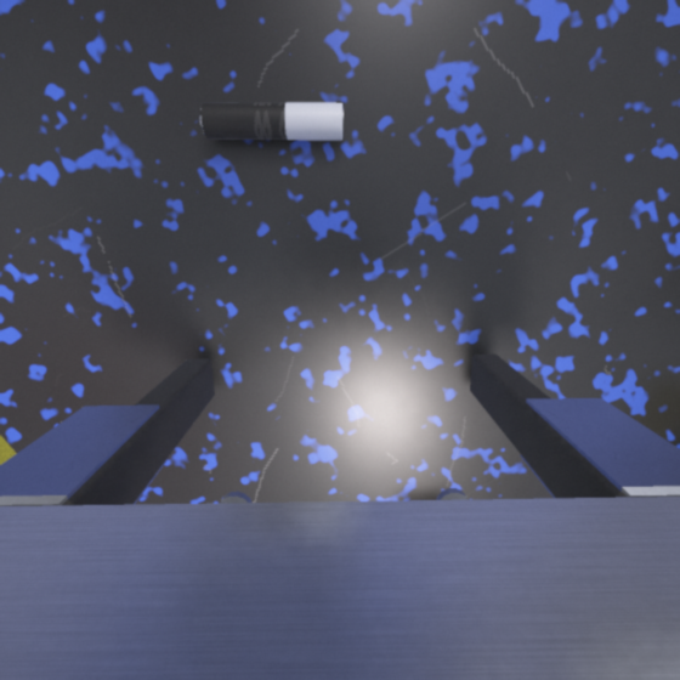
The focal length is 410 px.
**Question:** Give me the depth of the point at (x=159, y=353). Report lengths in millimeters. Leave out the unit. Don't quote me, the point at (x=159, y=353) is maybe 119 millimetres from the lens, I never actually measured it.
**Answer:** 153

